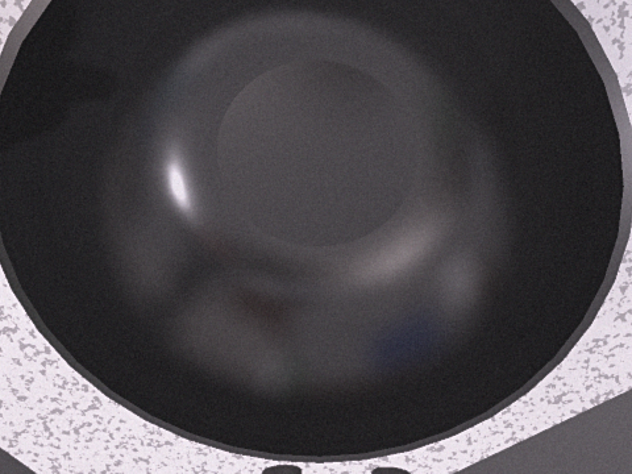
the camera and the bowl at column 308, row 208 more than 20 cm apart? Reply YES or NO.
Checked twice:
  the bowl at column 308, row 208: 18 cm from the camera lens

NO

